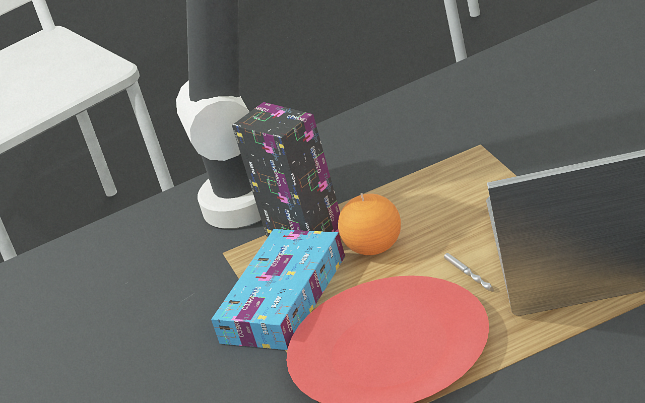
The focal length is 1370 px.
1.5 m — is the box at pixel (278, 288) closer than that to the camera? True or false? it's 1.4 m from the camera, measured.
True
